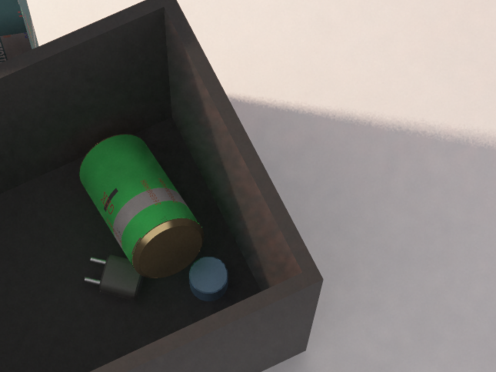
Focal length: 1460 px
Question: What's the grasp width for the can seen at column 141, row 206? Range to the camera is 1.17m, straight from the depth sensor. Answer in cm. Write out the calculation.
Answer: Distance ≈ 117.0 cm (as stated)
Edges: (108, 227), (172, 184)
Span in the image = √((172 - 108)² + (227 - 184)²) = 77 px
Physical span = distance · span in the image / focal length = 117.0 · 77 / 1460 = 6.2 cm
